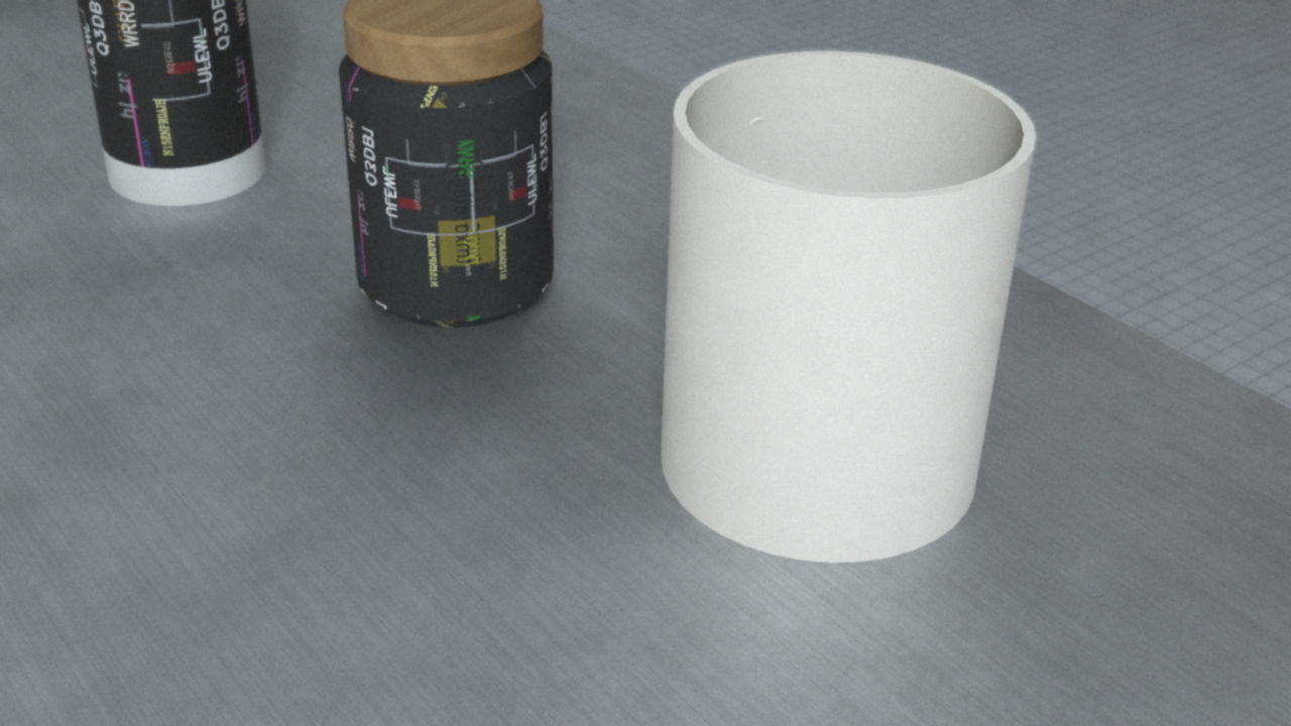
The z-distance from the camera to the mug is 36.8 cm.
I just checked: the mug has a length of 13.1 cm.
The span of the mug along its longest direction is 13.1 cm.
